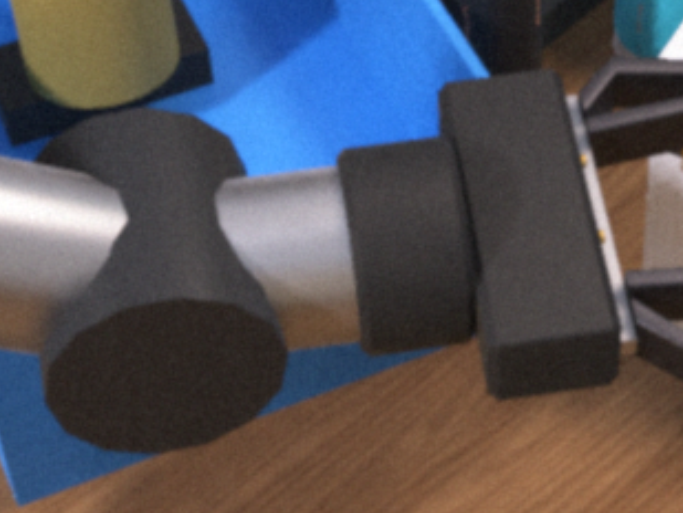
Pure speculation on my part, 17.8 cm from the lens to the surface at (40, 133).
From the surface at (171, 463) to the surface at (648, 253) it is 24.1 cm.
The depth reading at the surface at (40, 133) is 116.8 cm.
